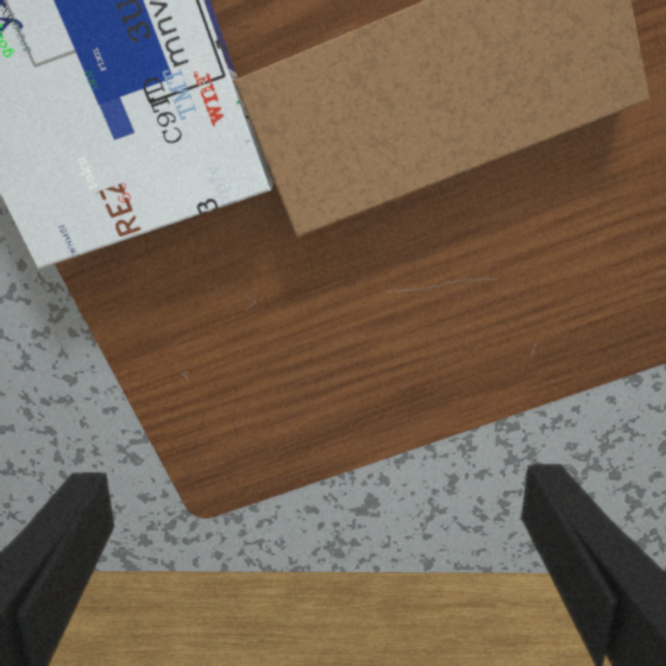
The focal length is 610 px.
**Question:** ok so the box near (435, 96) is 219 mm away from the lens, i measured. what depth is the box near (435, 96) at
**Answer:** 219 mm.

